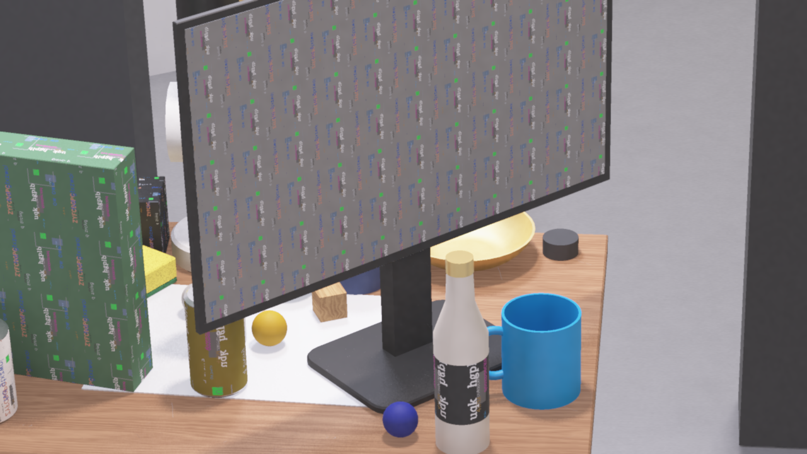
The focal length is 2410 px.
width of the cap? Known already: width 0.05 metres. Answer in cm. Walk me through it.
Actual size = 5.0 cm (from the question)
So the width is 5.0 cm.
